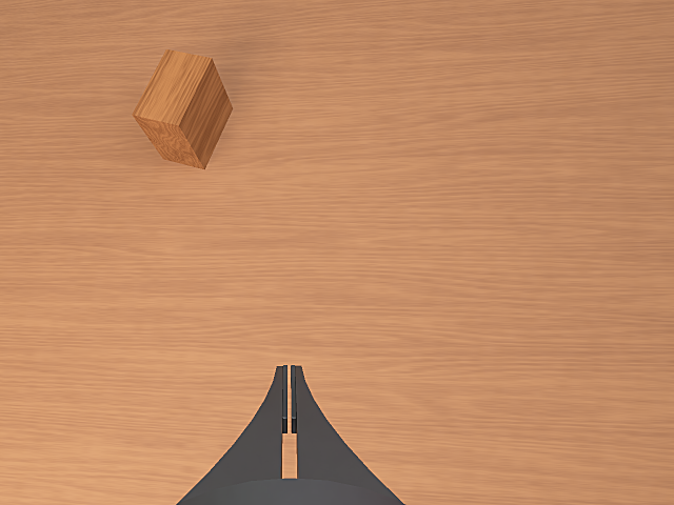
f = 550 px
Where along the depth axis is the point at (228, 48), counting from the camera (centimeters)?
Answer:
50.8 cm
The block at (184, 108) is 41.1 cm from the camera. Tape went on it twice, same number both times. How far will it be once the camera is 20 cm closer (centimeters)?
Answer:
21.1 cm
